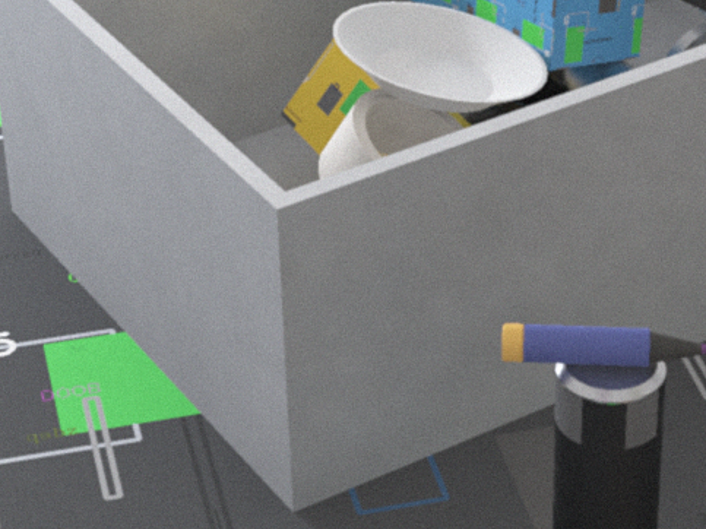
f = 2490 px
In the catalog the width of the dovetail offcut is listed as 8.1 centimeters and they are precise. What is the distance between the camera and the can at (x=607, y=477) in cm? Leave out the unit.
120.6
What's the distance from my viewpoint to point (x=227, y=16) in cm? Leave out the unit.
179.5
